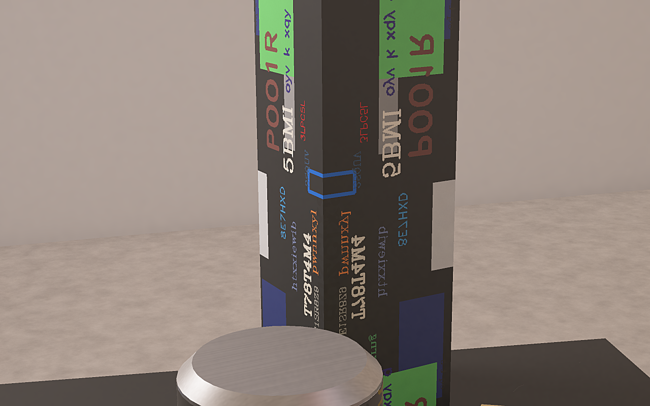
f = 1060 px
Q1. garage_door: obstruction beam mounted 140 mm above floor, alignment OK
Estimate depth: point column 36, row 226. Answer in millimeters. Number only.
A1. 3103

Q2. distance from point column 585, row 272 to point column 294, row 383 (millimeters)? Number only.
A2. 2662

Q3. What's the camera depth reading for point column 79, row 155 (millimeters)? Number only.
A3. 3089

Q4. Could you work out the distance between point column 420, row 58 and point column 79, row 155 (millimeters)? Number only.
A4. 2715

